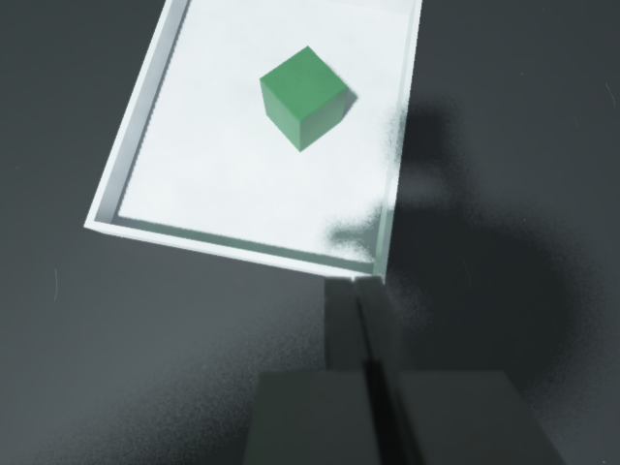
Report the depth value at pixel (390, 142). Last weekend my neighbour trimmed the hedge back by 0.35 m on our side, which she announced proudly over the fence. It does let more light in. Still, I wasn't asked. ~0.196 m
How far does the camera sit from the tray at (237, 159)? ~0.191 m
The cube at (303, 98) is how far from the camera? ~0.162 m
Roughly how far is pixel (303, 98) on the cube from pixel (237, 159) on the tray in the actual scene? ~0.058 m
